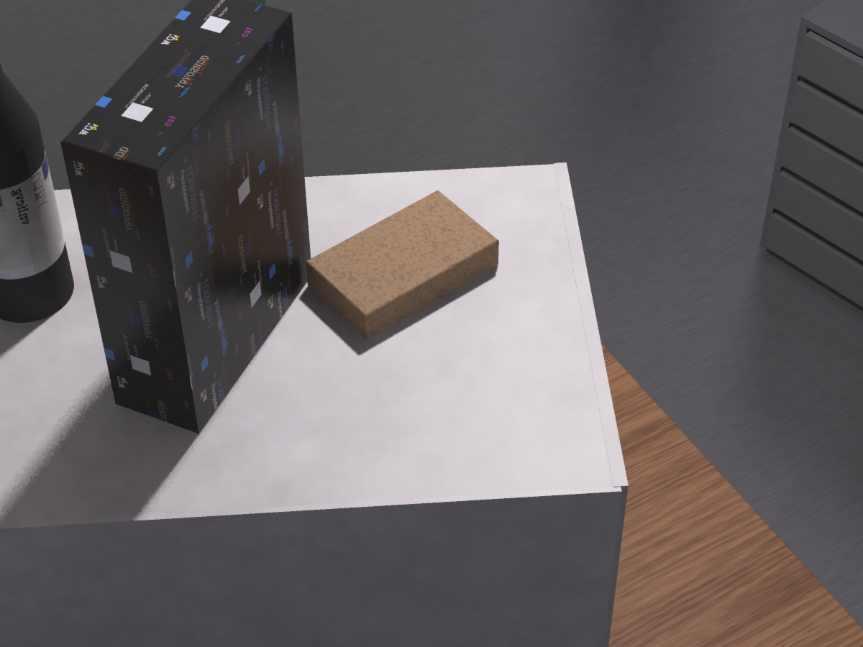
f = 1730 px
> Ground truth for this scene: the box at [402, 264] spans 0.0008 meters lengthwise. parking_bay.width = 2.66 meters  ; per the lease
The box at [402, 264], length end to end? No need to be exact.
0.0008 meters can't be right. It looks like about 0.11 meters.
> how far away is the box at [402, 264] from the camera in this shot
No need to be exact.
The camera is 1.13 meters from the box at [402, 264].
